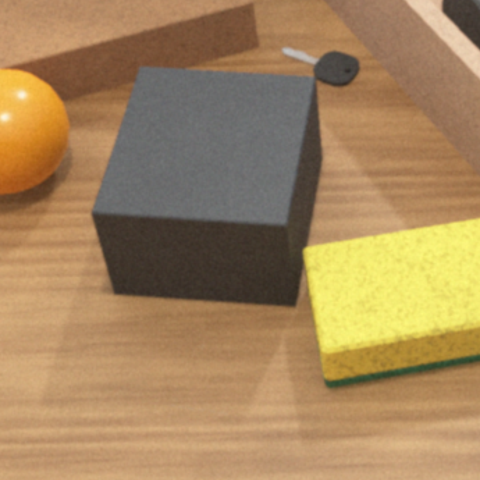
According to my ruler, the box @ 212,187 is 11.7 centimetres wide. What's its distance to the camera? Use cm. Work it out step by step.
True size = 11.7 cm (as stated)
Opposite edges: (103, 178), (317, 192)
Size in pixels = sqrt((317 - 103)**2 + (192 - 178)**2) = 214 px
Focal length ~ 1300 px
Depth = focal length * true size / size in pixels = 1300 * 11.7 / 214 = 71.1 cm
